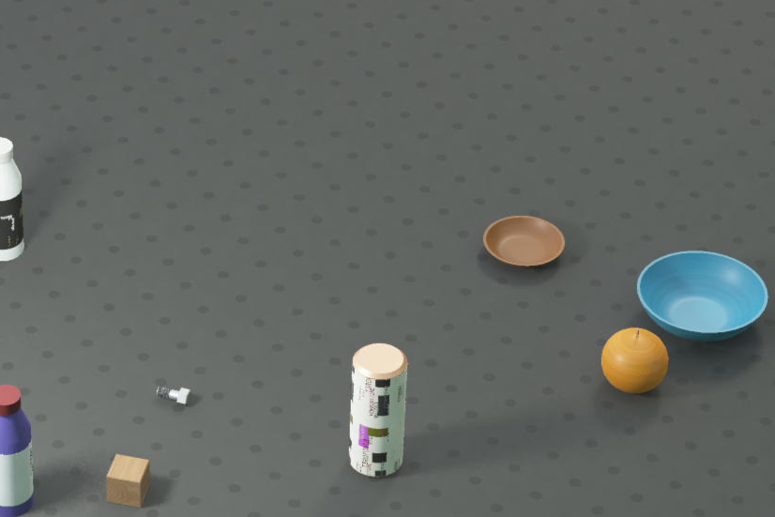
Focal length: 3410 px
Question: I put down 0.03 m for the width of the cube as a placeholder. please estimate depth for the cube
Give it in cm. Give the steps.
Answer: True size ≈ 4.3 cm
Edges: (106, 476), (149, 484)
Apparent size = sqrt((149 - 106)^2 + (484 - 476)^2) = 44 px
Distance = focal length * true size / apparent size = 3410 * 4.3 / 44 = 333.2 cm
